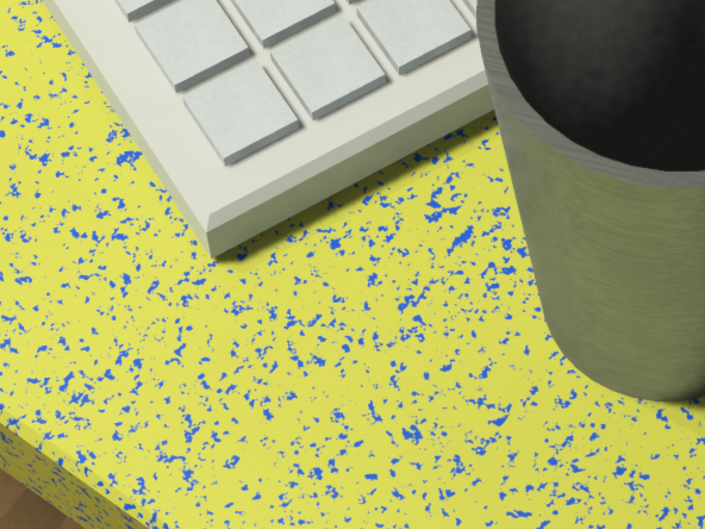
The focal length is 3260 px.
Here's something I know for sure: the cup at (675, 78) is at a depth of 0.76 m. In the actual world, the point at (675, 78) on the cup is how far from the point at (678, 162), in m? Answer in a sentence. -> I get 0.033 m.
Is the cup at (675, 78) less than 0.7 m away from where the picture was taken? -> No.
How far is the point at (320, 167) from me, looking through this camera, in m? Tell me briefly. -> Depth: 0.79 m.
